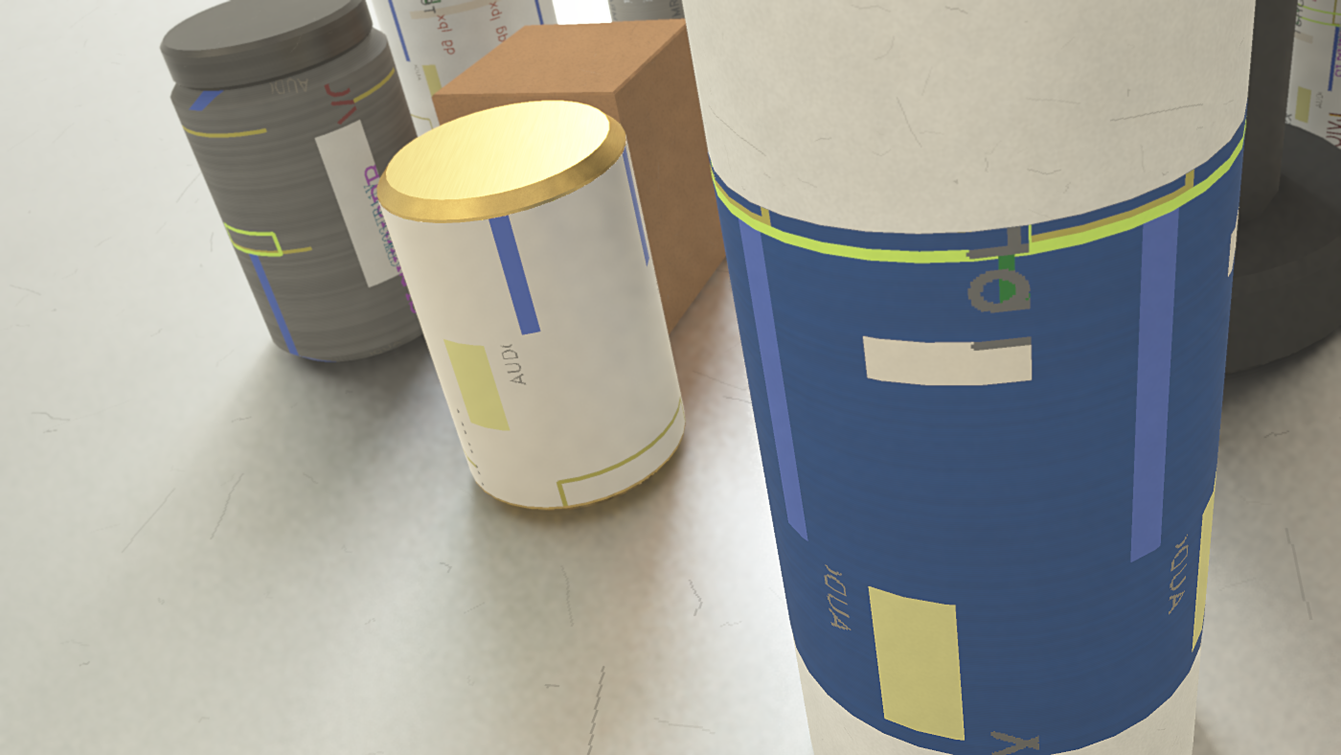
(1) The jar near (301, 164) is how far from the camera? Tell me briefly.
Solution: The depth is 441 mm.
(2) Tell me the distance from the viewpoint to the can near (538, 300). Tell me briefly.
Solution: Roughly 343 mm from the viewpoint.
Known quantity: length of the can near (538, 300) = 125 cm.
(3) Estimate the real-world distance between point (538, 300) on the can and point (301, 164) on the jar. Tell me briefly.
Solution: It comes to 148 mm.
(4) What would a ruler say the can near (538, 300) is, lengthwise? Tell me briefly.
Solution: Roughly 125 mm. The 125 cm figure must have the wrong number or unit.
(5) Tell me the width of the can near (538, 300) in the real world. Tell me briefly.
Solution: The can near (538, 300): about 71 mm.
